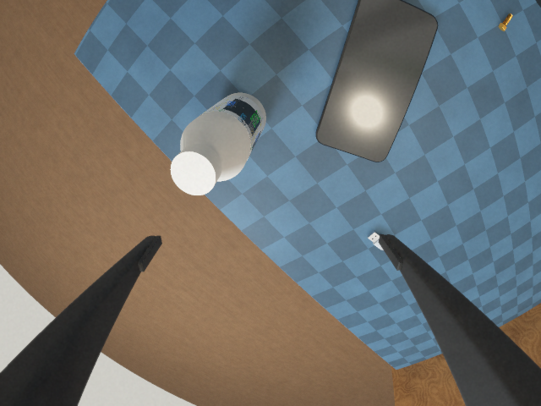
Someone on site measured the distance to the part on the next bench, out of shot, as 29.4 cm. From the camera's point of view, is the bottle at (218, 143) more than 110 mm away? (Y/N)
Y

